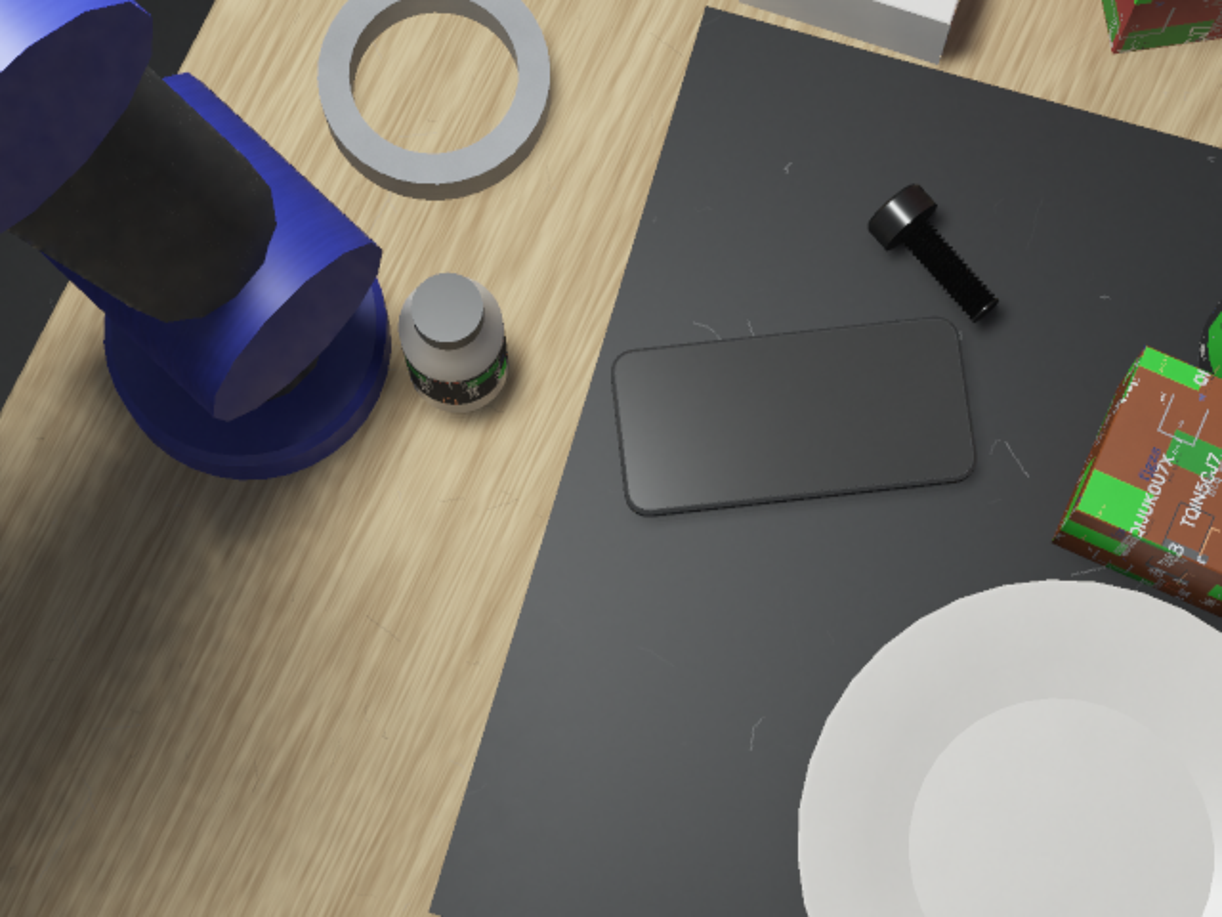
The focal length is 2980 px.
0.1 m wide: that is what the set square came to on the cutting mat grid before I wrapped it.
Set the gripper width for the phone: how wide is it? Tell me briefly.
Just about 0.08 m.
